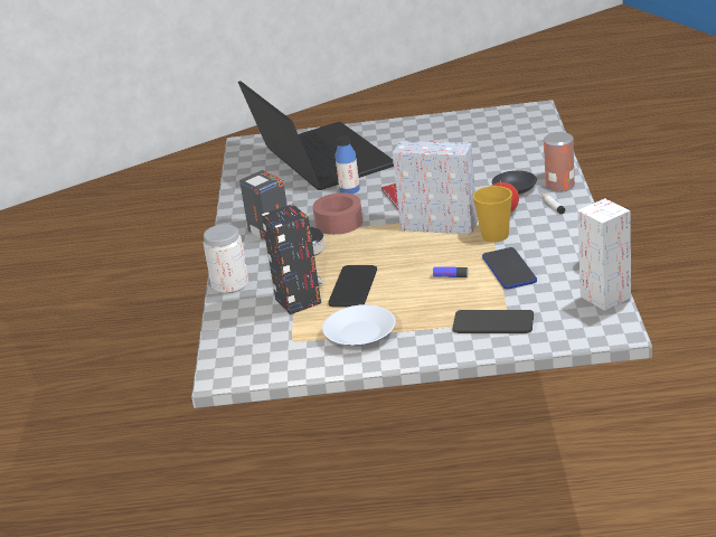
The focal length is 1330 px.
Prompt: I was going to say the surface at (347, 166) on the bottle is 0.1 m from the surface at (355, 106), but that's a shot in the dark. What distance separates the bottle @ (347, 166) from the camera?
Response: 3.08 m.

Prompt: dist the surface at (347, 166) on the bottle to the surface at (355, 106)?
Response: 2.61 m.

